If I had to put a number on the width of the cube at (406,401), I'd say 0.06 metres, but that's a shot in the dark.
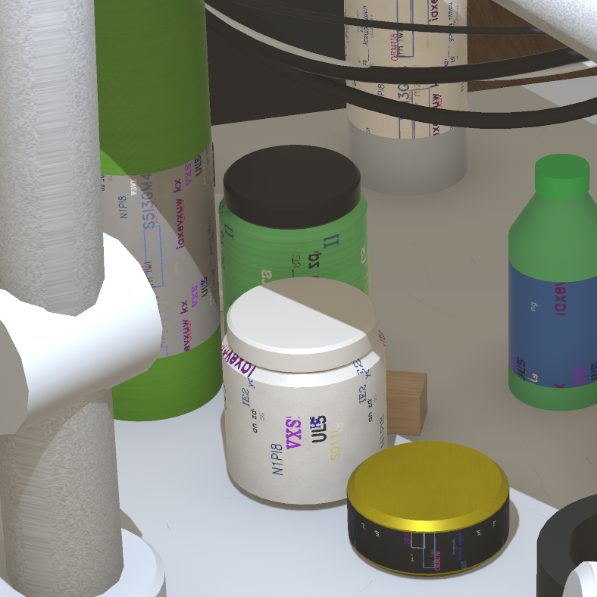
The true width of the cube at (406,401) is 0.02 metres.
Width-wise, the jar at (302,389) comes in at 0.09 metres.
